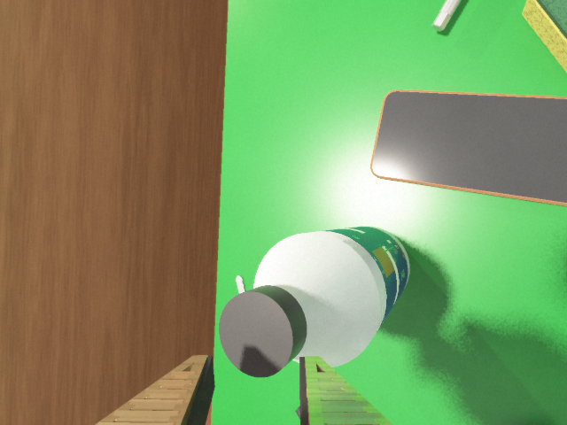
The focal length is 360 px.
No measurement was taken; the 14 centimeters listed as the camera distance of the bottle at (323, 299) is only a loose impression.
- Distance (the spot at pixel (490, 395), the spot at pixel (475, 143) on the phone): 18.2 centimeters
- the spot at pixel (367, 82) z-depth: 29.7 centimeters
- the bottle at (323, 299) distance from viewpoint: 14.4 centimeters
